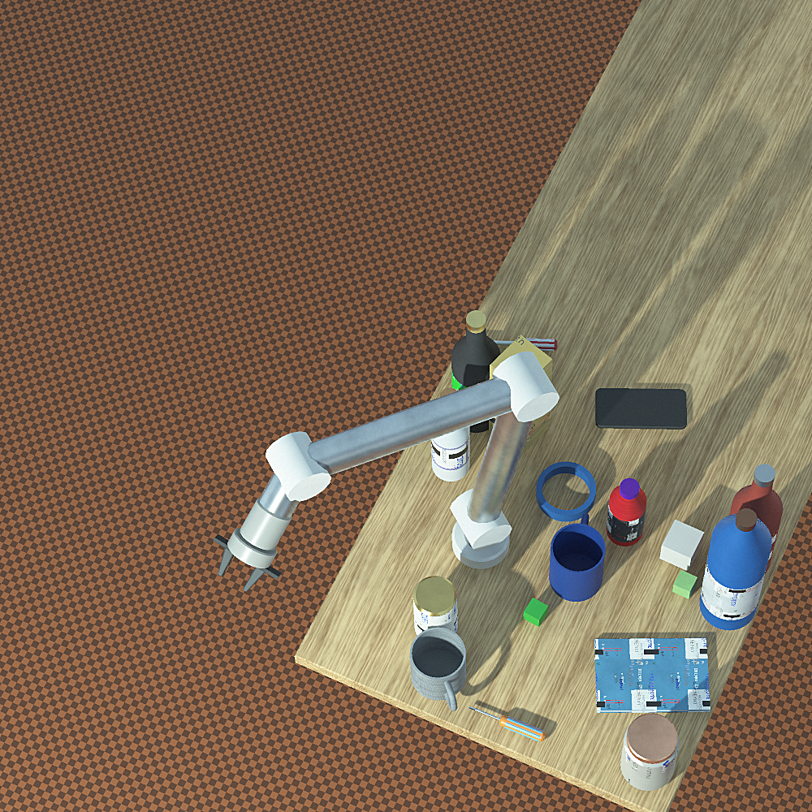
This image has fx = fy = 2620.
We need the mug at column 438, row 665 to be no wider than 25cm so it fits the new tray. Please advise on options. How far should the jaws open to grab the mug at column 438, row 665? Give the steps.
Depth ≈ 389.7 cm
Edge pixels: (411, 669), (465, 669)
Size in pixels = 465 - 411 = 54 px
Real size = depth · size in pixels / focal length = 389.7 · 54 / 2620 = 8.0 cm
